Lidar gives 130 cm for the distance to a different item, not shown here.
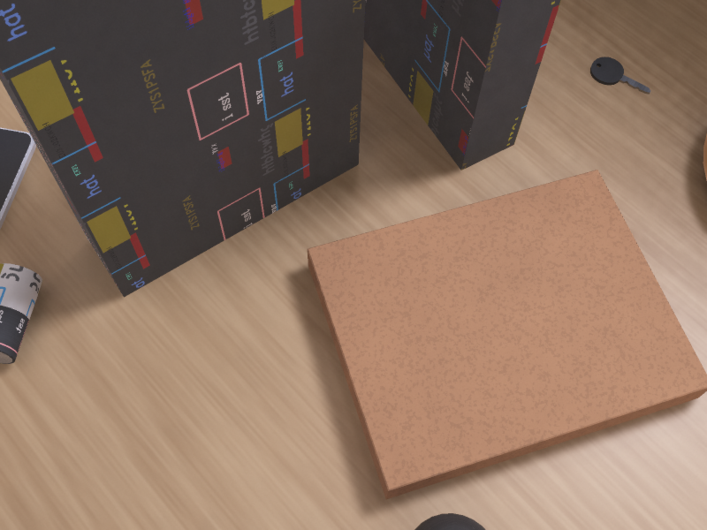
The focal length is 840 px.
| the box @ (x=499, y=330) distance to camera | 56.7 cm |
